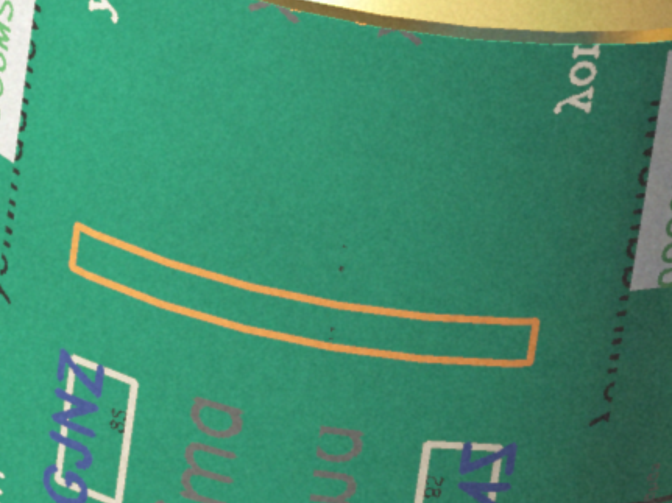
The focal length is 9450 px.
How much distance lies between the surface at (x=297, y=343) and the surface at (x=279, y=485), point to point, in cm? 1cm
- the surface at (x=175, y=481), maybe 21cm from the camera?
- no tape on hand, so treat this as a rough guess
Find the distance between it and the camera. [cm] 69cm
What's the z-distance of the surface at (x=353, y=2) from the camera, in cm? 67cm
